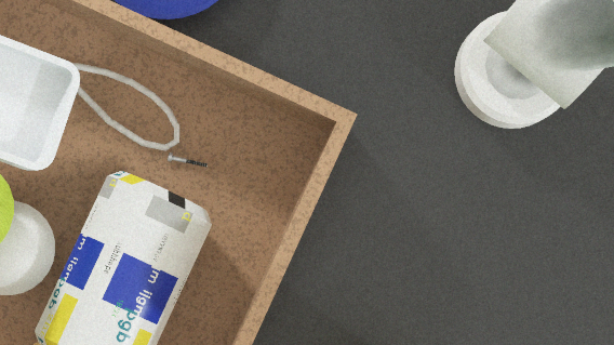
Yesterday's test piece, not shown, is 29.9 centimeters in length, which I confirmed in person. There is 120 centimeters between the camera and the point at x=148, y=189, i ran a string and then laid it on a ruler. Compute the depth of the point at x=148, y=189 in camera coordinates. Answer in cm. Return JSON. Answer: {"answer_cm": 120}
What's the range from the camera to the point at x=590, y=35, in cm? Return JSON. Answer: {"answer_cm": 77.7}
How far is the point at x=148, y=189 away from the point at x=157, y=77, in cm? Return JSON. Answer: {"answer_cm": 10.4}
